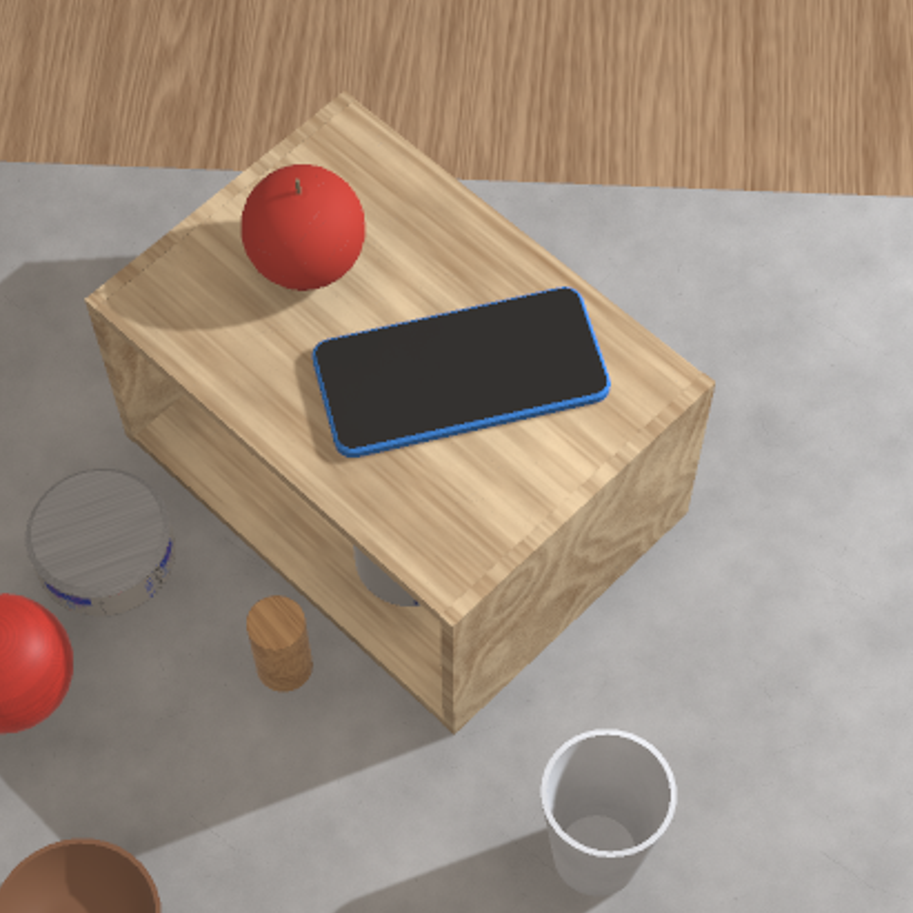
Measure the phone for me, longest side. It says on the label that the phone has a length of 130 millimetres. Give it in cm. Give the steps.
Physical size ≈ 13.0 cm (given)
No estimate is needed, so the answer is 13.0 cm.
